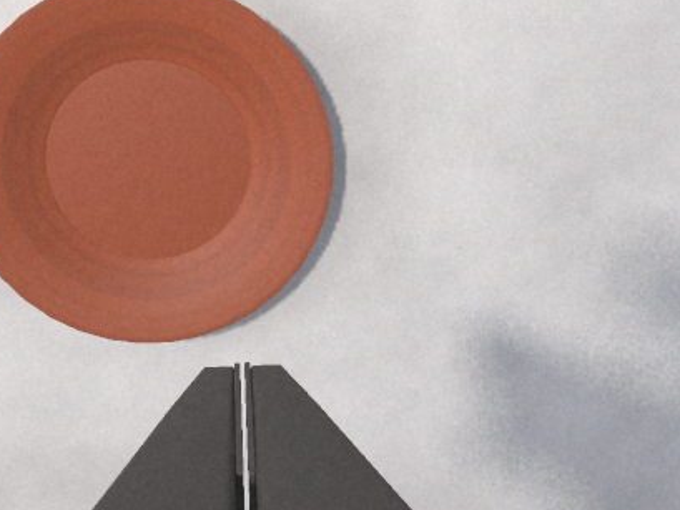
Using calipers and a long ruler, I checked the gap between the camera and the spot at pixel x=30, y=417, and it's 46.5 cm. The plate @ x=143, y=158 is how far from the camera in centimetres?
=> ~41.9 cm
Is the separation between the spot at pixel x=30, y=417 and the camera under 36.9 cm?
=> no
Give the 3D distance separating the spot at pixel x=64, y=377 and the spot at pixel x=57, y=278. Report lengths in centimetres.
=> ~7.1 cm
